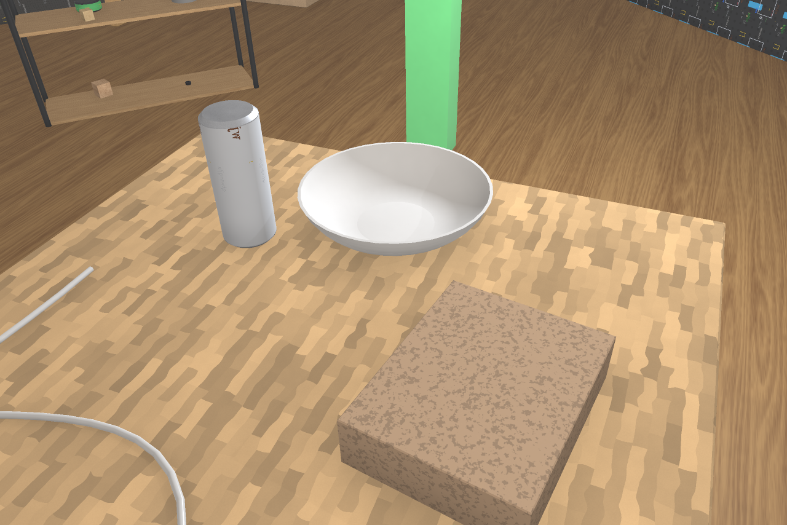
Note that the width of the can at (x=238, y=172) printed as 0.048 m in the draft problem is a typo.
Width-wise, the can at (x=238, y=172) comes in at 0.051 m.
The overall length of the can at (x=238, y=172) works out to 0.138 m.
